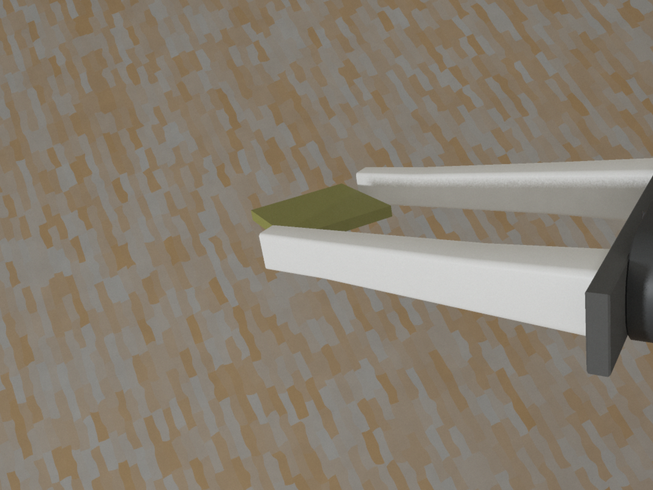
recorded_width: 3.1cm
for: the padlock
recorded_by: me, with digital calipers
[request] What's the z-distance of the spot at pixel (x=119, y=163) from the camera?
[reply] 154.2cm
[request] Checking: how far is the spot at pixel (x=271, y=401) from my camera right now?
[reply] 131.2cm
